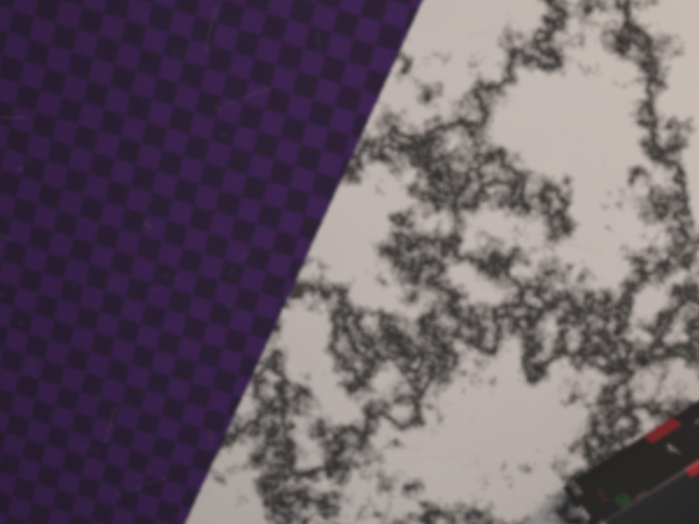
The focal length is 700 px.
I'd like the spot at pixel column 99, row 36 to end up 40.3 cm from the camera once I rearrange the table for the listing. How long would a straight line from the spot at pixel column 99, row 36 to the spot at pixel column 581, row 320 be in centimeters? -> 24.5 cm
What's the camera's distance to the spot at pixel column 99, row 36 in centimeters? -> 32.3 cm
